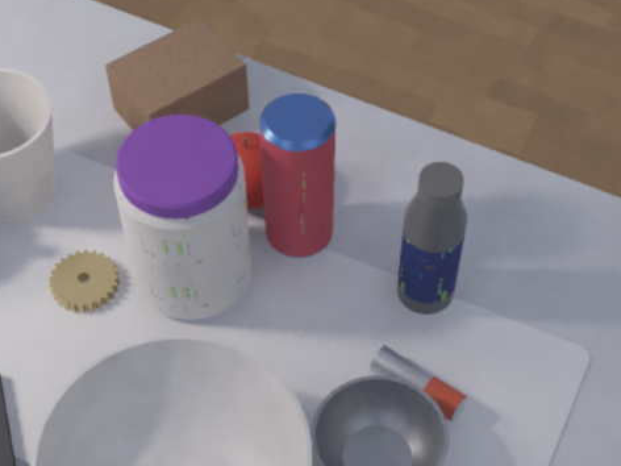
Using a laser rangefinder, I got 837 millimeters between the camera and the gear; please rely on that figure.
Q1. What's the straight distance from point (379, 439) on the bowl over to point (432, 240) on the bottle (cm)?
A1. 13.5

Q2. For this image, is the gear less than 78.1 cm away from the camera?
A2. No.

